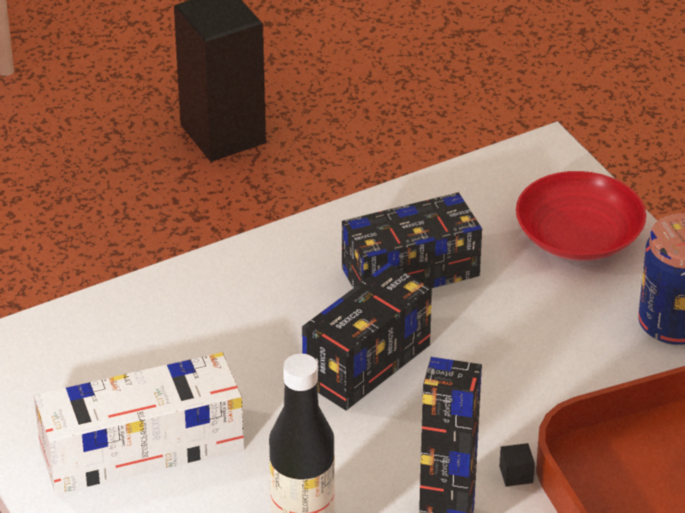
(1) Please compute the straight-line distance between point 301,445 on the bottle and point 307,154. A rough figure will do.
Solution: My estimate is 6 ft.
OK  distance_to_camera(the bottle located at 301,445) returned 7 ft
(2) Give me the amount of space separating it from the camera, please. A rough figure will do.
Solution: It's 7 ft away.
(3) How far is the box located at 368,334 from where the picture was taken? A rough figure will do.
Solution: The depth is 8 ft.
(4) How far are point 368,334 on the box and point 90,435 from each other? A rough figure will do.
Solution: 1 ft
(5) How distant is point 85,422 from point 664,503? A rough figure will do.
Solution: Straight line: 2 ft.
